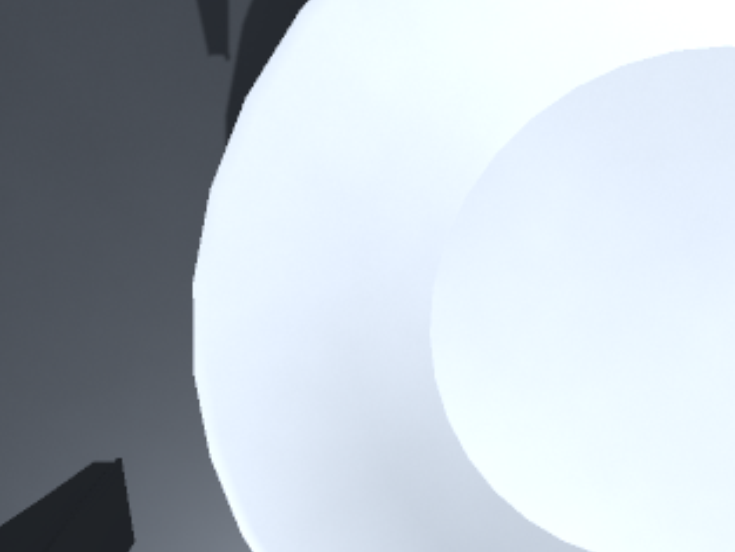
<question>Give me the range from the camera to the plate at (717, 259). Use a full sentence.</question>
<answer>The z-distance from the camera to the plate at (717, 259) is 19.8cm.</answer>
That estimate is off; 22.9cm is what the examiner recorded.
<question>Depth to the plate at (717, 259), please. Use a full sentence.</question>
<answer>The range from the camera to the plate at (717, 259) is 22.9cm.</answer>
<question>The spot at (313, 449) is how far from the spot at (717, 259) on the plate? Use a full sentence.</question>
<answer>Taking depth into account, the spot at (717, 259) on the plate and the spot at (313, 449) are 11.5cm apart.</answer>
